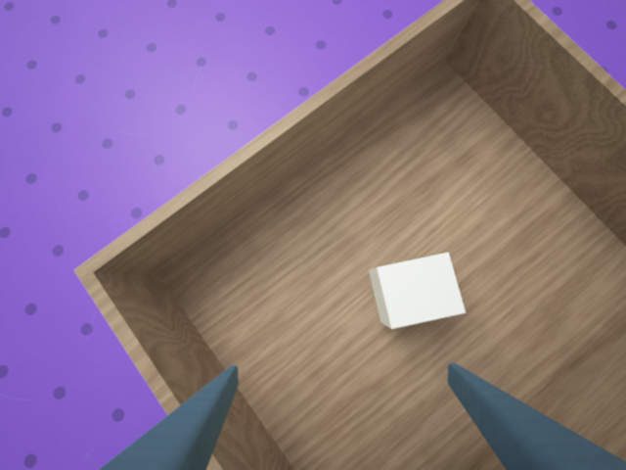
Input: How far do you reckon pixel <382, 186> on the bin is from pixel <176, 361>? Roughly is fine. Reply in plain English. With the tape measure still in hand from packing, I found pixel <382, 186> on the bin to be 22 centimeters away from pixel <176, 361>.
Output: Between pixel <382, 186> on the bin and pixel <176, 361>, the distance is 22 centimeters.
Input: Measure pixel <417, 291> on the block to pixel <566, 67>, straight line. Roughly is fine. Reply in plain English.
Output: From pixel <417, 291> on the block to pixel <566, 67> it is 20 centimeters.
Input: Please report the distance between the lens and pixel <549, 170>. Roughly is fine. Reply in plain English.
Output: Relative to the camera, pixel <549, 170> sits at a depth of 28 centimeters.
